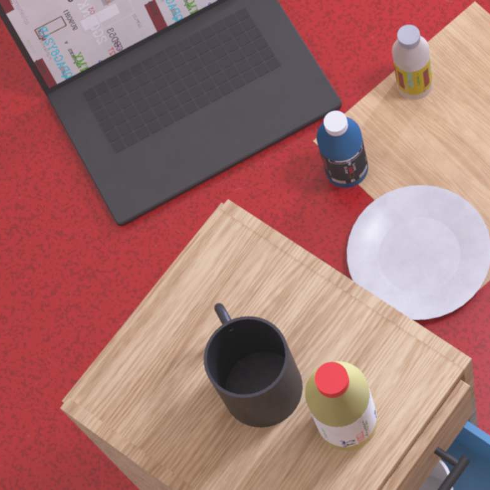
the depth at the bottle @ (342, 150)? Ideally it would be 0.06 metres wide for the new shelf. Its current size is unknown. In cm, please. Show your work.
True size: about 5.9 cm
Opposite edges: (320, 154), (363, 143)
Size in pixels = sqrt((363 - 320)^2 + (154 - 143)^2) = 44 px
Focal length: about 1570 px
Depth = focal length * true size / size in pixels = 1570 * 5.9 / 44 = 210.5 cm
